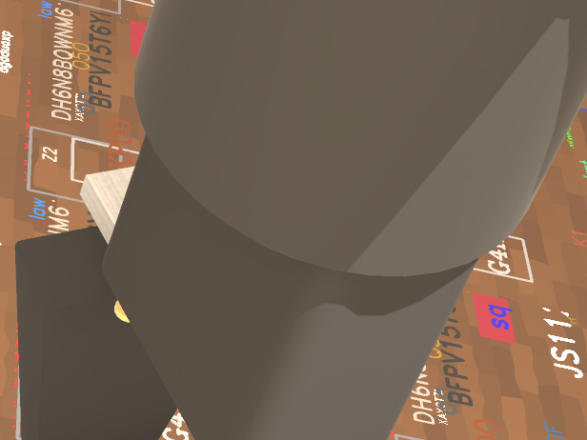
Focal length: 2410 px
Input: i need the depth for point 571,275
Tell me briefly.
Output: Around 259 centimetres.
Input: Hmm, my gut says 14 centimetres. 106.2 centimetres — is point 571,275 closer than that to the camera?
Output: No
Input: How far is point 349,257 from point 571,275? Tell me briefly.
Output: Looks like 227.4 centimetres.
